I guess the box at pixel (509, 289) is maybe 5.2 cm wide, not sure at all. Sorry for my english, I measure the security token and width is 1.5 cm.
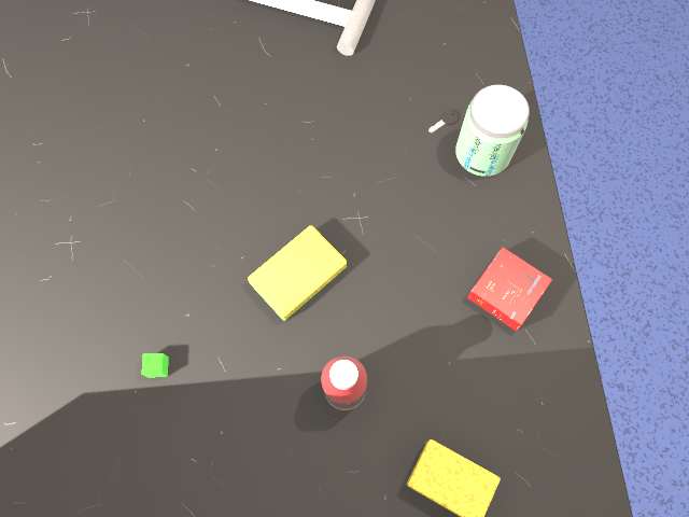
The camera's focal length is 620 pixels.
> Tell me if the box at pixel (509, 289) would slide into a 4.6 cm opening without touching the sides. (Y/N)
N.
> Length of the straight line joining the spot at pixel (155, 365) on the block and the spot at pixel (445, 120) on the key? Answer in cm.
51.4
